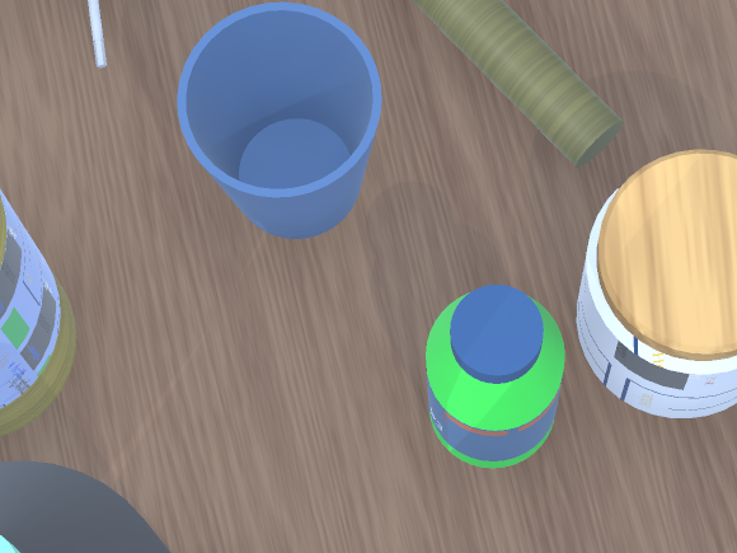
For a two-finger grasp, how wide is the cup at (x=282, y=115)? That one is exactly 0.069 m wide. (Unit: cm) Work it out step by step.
True span: about 6.9 cm, as given
There's nothing to calculate: the width is 6.9 cm.
